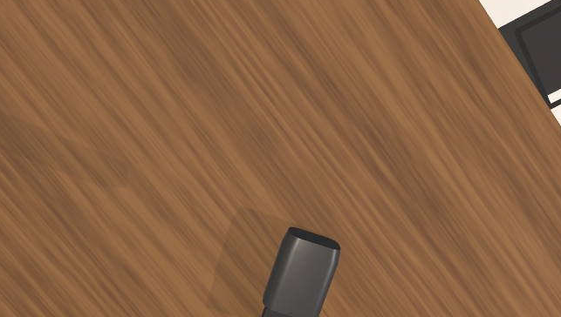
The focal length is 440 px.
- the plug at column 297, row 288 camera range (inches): 7.1
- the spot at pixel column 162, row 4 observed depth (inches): 7.3
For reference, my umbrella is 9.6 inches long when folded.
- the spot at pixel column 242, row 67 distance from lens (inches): 7.4
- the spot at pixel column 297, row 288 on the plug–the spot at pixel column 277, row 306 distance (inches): 0.4
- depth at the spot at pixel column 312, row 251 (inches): 7.1
